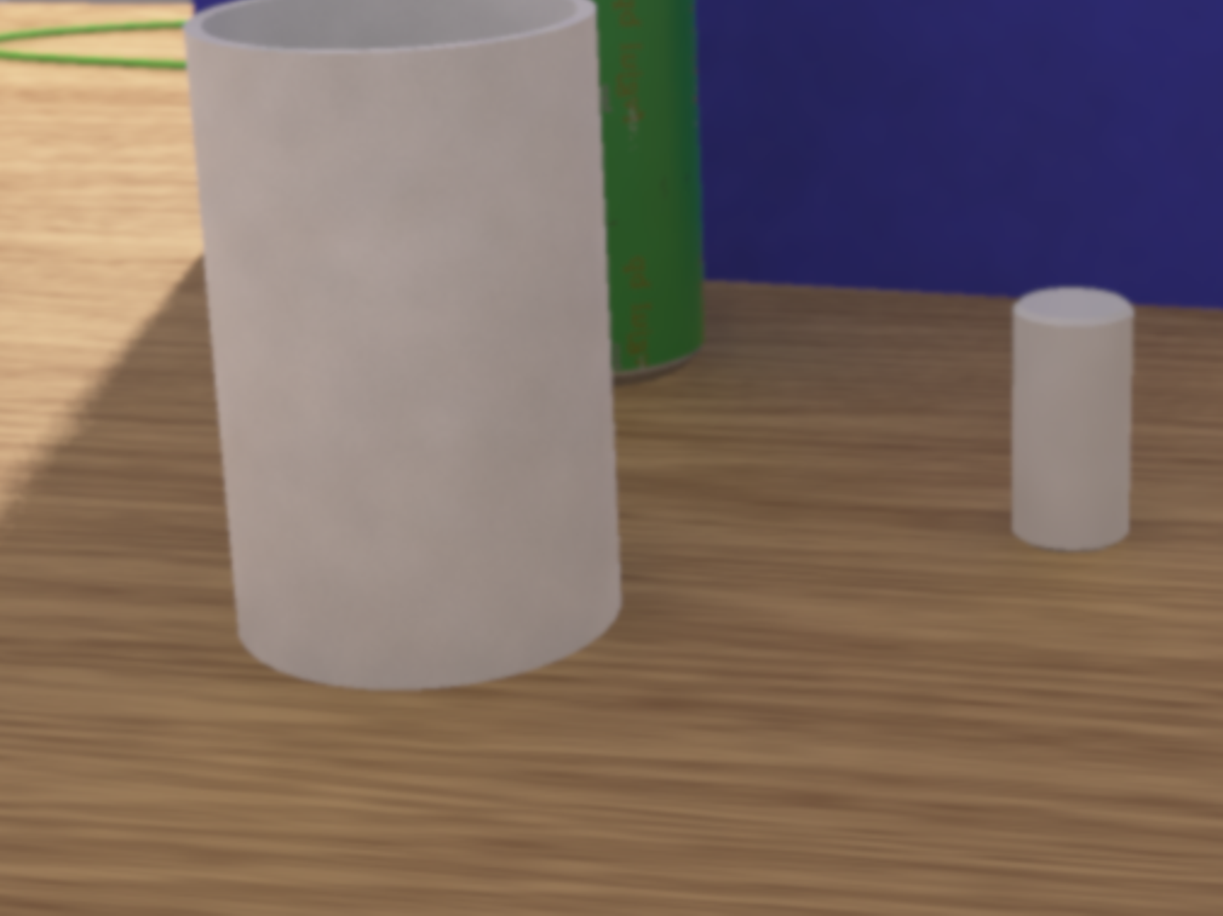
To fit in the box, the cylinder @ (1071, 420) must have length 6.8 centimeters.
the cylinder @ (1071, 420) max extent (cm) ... 5.1
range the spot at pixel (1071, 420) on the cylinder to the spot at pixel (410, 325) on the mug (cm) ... 13.6
